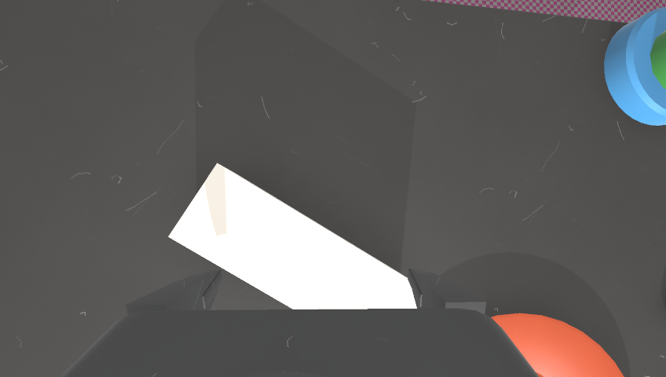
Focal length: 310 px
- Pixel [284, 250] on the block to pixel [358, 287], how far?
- 4.6 centimeters
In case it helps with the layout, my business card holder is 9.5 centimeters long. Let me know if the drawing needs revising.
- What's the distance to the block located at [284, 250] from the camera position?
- 17 centimeters
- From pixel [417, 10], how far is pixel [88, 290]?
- 30.1 centimeters
